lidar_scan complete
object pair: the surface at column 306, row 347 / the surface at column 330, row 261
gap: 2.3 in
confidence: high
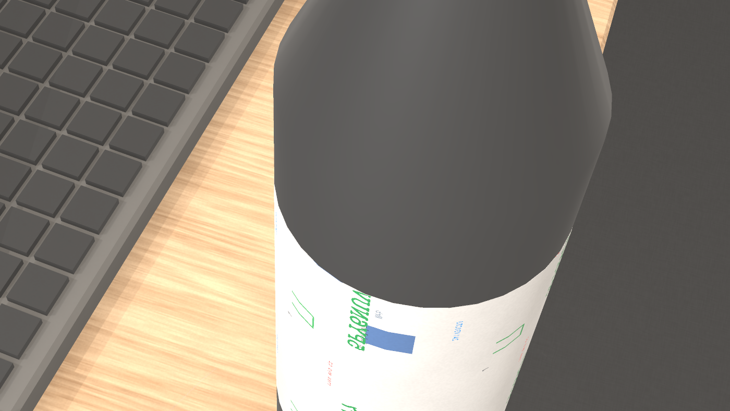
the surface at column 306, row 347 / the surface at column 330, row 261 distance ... 2.3 in
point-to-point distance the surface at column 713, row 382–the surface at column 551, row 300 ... 8.3 in
